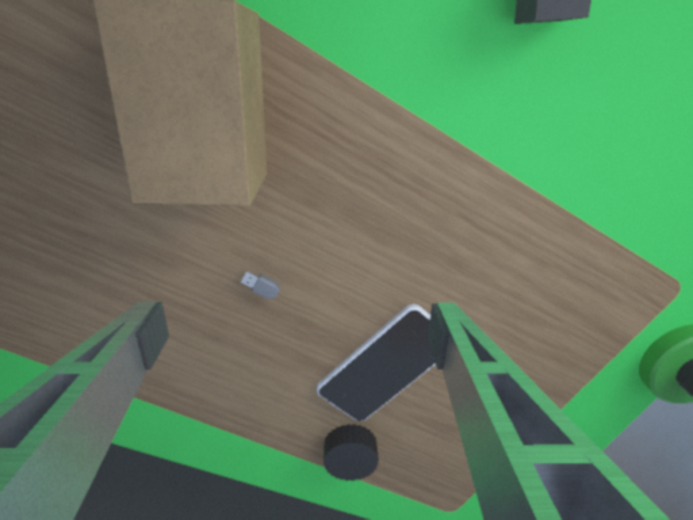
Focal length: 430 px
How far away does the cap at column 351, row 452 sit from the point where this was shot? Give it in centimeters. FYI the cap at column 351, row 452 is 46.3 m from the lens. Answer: That 46.3 m doesn't fit this picture. I'd estimate 46.3 cm.
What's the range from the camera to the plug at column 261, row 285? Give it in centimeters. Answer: 38.8 cm
